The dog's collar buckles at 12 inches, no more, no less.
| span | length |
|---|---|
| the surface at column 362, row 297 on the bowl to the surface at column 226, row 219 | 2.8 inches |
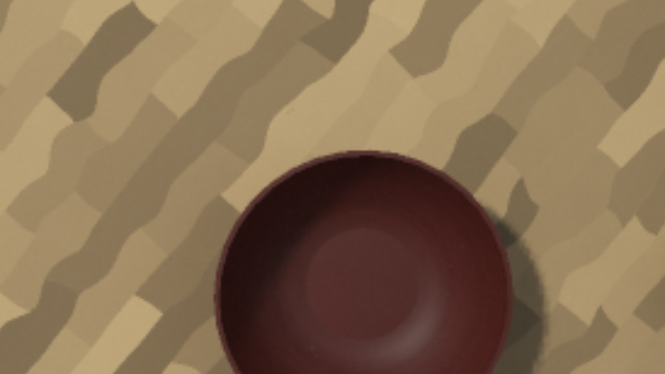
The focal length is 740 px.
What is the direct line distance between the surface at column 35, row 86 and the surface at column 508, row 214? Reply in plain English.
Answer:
I get 8.6 inches.
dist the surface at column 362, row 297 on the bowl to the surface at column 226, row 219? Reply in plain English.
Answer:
I get 2.8 inches.
